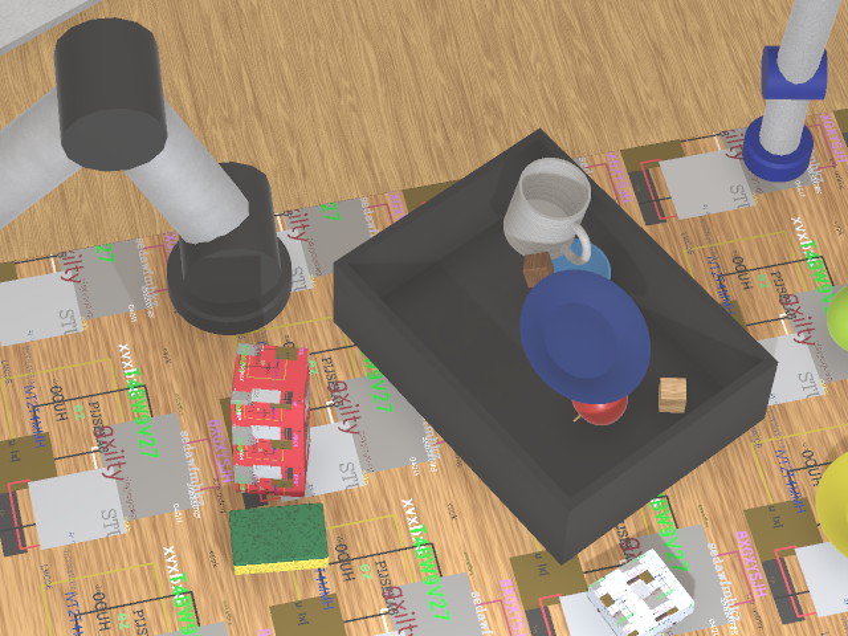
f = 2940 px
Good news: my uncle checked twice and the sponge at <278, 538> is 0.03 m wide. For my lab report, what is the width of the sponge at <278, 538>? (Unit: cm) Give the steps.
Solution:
Real span ≈ 3.0 cm, as given
So the width is 3.0 cm.
